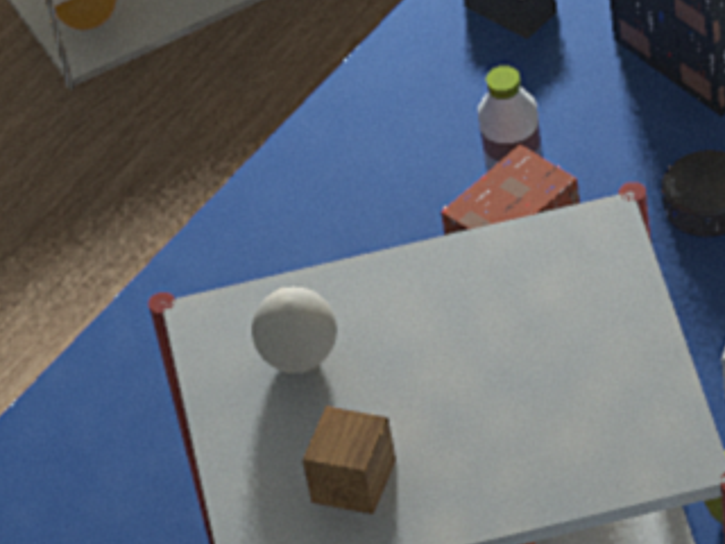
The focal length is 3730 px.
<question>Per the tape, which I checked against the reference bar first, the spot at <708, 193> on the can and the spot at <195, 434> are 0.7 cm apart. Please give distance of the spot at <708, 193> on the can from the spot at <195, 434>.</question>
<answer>0.7 cm can't be right. It looks like about 0.7 m.</answer>
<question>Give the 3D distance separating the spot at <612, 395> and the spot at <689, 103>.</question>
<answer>approximately 0.72 m</answer>
